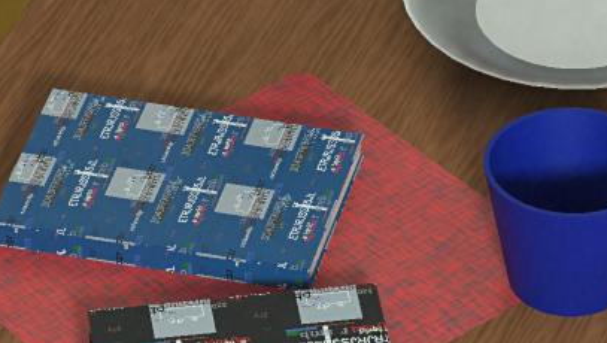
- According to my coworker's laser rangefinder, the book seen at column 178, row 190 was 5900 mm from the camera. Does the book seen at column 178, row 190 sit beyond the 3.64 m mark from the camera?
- yes
